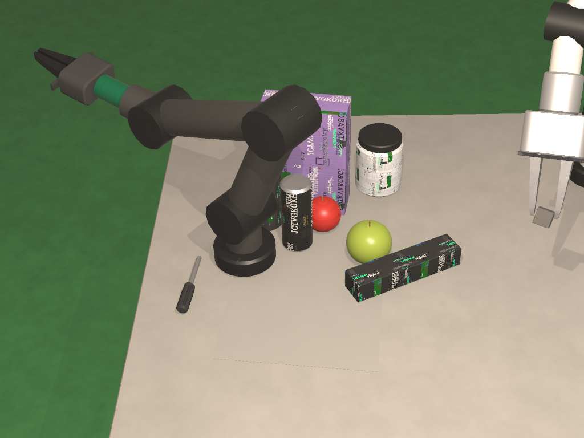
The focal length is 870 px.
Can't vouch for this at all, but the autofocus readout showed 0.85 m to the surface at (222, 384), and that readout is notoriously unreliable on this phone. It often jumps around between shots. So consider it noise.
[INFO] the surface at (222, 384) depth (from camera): 1.29 m.
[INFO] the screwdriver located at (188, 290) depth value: 1.41 m.
